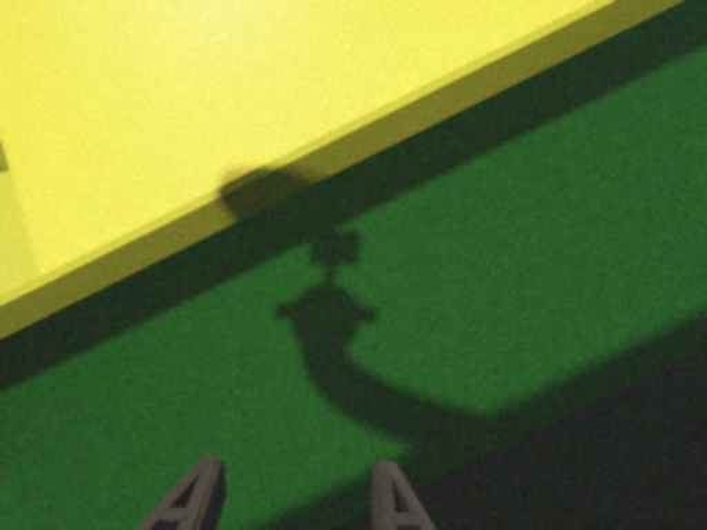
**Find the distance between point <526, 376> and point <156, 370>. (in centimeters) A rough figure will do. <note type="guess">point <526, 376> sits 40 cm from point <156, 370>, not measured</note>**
Approximately 63 cm

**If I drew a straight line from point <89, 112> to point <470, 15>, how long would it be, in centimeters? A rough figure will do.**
Approximately 11 cm

